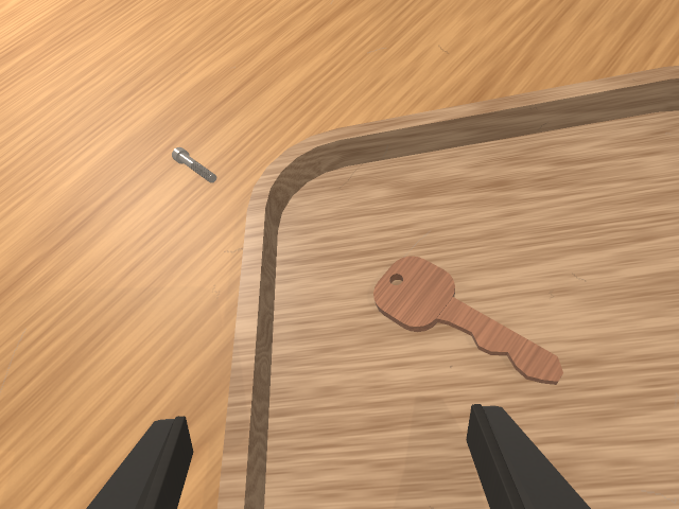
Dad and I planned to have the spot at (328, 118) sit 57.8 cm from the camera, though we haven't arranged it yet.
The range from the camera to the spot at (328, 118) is 19.5 cm.
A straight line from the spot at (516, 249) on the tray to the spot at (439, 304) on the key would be 3.1 cm long.
